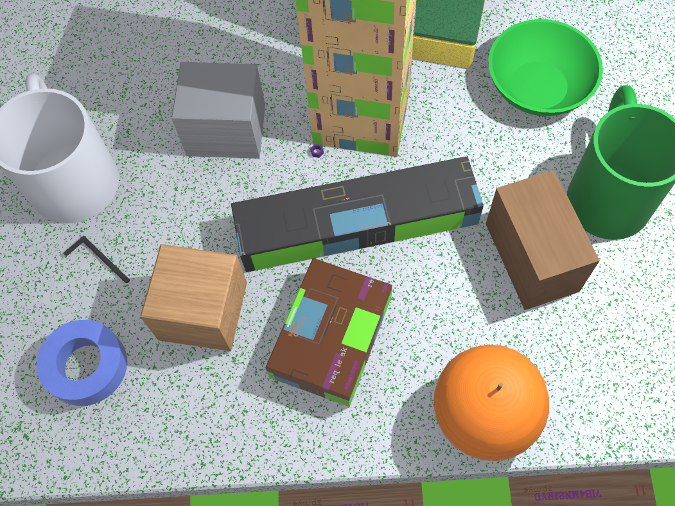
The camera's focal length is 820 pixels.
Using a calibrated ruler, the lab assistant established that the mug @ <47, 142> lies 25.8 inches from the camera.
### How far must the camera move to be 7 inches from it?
18.8 inches

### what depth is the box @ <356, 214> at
approx. 23.7 inches

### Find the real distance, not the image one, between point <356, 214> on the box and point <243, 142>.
approx. 4.4 inches

